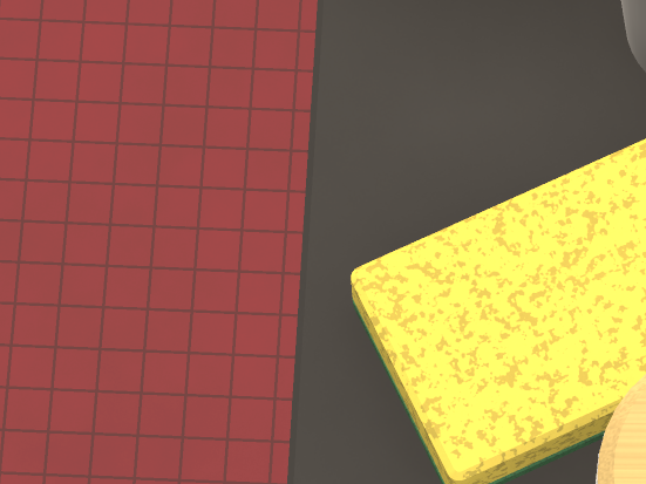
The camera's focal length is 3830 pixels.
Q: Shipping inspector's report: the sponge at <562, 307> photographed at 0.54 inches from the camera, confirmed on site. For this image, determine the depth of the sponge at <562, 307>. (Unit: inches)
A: 0.54 inches can't be right. It looks like about 42.8 inches.
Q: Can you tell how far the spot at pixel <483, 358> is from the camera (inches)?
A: Close to 42.7 inches.
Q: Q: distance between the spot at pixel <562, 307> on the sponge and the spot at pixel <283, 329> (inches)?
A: Looks like 27.6 inches.
